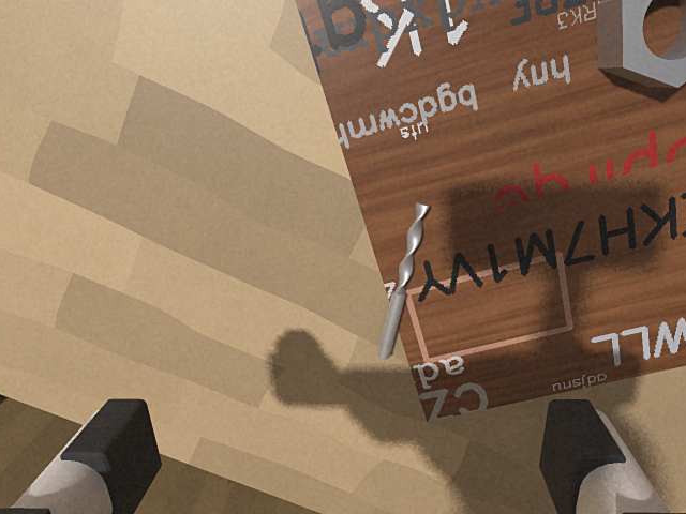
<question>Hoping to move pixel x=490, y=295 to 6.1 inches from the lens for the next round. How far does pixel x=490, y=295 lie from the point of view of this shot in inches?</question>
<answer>6.9</answer>
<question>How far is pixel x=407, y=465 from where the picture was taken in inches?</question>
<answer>8.4</answer>
